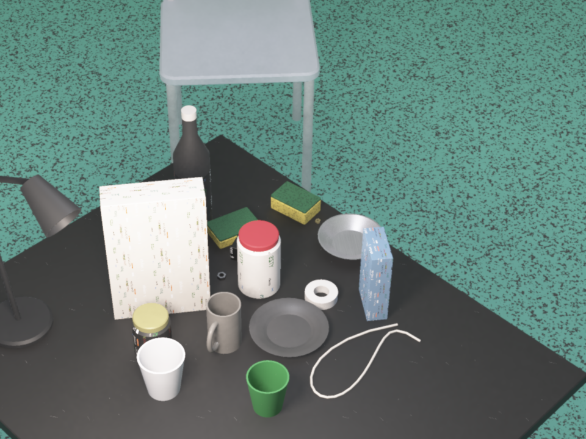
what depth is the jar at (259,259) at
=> Estimated at 2.34 meters.
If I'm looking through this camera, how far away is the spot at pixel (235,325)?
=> I'd estimate 2.27 meters.
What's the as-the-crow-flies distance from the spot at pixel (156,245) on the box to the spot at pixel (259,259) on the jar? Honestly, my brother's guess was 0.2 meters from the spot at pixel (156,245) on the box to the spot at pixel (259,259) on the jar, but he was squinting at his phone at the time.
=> Around 0.21 meters.
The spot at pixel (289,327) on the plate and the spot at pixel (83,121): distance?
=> It's about 1.71 meters.
